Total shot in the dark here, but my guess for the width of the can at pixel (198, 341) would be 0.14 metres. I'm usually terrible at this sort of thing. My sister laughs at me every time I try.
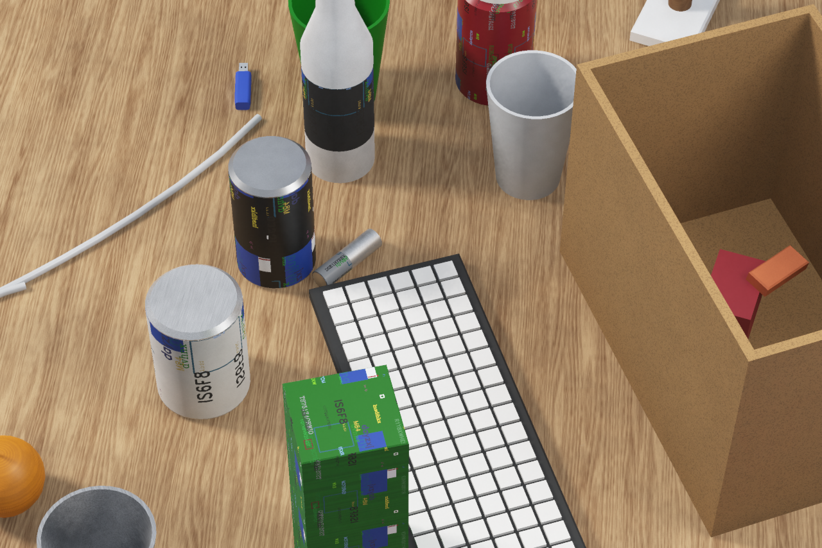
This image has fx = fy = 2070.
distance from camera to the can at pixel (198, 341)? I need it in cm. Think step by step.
True size ≈ 7.3 cm
Endpoints: (151, 347), (246, 335)
Size in pixels = sqrt((246 - 151)^2 + (347 - 335)^2) = 96 px
Distance from the camera = focal length * true size / size in pixels = 2070 * 7.3 / 96 = 157.4 cm
